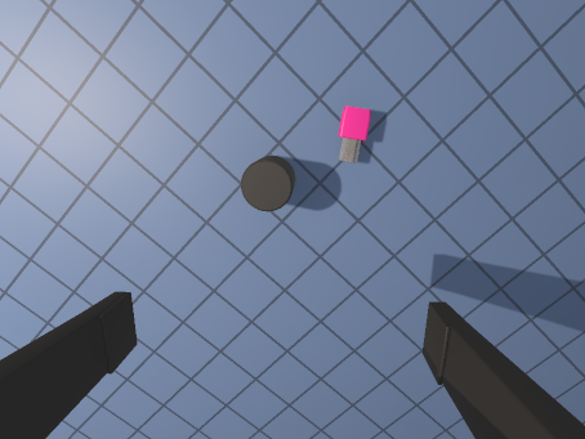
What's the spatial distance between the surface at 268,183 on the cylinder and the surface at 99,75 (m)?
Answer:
Approximately 0.135 metres
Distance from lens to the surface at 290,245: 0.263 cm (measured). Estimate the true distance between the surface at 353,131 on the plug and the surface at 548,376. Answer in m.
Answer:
Approximately 0.264 metres
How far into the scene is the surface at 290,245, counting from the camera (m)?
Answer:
It looks closer to 0.263 metres, so I'd double-check that 0.263 cm.
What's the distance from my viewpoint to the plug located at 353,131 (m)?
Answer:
Approximately 0.227 metres
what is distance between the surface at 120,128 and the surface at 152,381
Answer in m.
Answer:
Approximately 0.21 metres
